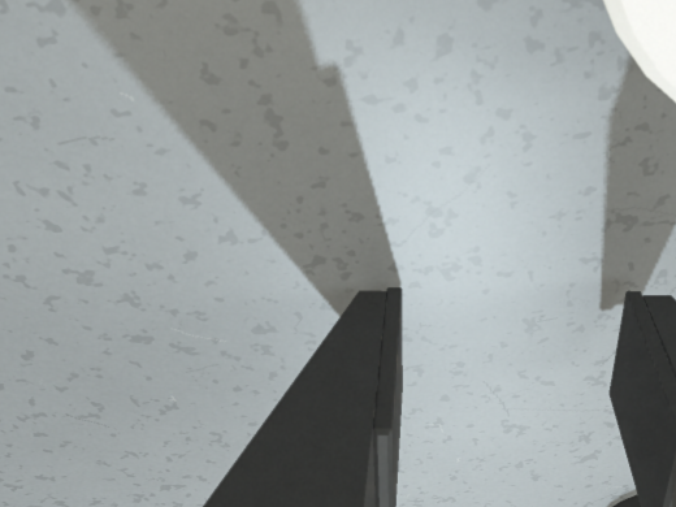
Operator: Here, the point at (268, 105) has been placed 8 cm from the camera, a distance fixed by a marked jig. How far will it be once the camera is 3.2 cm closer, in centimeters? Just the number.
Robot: 4.8
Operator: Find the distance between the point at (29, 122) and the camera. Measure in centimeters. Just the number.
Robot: 8.2
